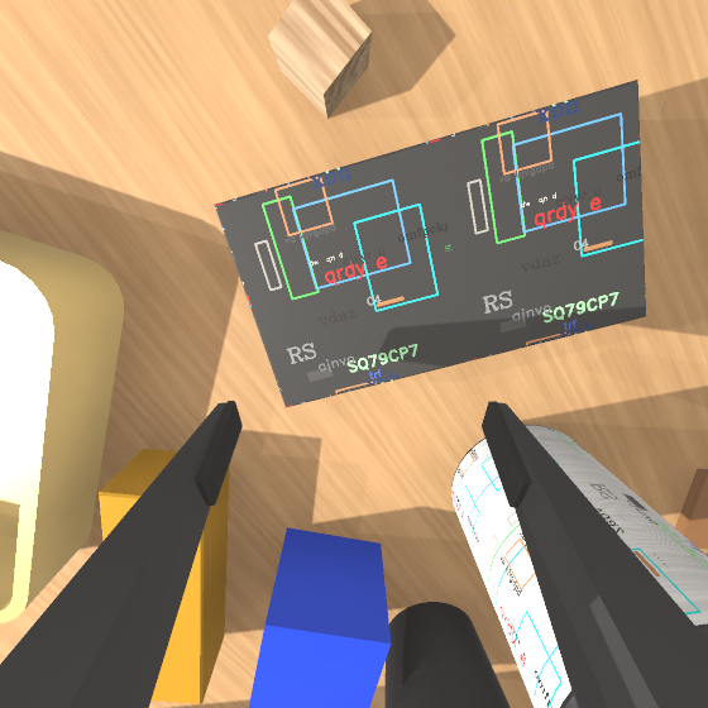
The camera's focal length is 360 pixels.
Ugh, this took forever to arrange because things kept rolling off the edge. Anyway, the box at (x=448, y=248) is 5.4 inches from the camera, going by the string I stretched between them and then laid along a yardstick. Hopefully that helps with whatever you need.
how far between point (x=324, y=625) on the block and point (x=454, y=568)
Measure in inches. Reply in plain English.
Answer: The distance from point (x=324, y=625) on the block to point (x=454, y=568) is 4 inches.
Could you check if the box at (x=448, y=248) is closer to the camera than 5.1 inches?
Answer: No
